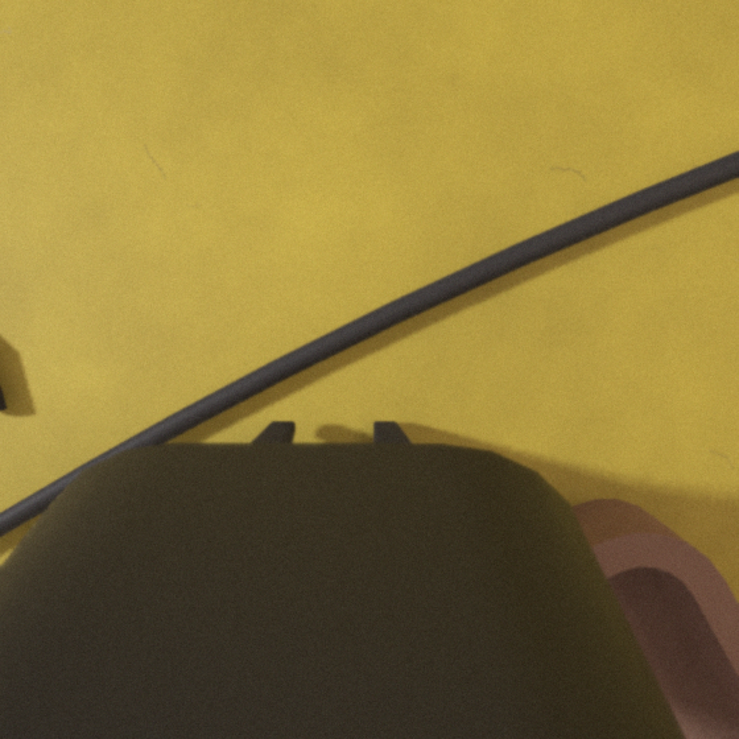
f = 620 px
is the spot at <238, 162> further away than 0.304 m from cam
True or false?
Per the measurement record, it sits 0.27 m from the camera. false
